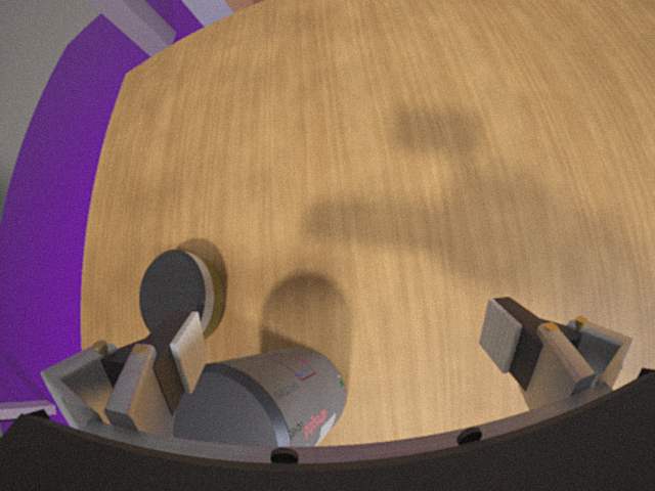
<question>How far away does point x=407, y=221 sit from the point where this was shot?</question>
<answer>It's roughly 231 mm from the lens.</answer>
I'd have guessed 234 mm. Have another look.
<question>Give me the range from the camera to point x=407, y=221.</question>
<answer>Somewhere near 231 mm.</answer>
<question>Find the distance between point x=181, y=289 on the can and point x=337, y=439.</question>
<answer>About 174 mm apart.</answer>
